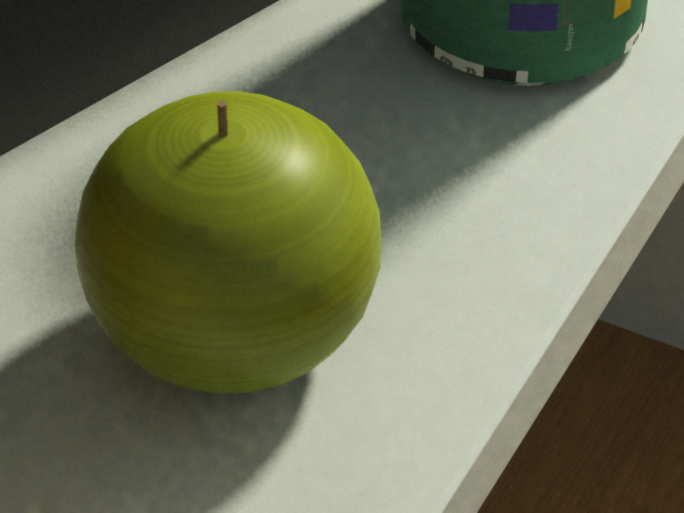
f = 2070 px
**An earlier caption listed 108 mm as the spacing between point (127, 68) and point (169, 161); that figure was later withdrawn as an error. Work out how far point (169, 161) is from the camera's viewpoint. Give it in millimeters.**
530 mm

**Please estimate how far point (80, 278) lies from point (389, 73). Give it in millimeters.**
161 mm

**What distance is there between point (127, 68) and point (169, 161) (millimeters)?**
144 mm

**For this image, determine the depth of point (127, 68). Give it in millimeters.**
667 mm

